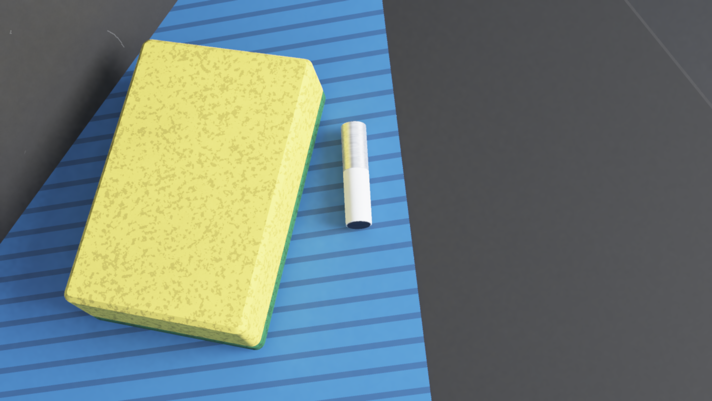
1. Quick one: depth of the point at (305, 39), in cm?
around 45.4 cm
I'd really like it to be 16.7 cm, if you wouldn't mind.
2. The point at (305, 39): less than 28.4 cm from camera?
no
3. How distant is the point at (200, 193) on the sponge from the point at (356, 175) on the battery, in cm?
around 6.3 cm
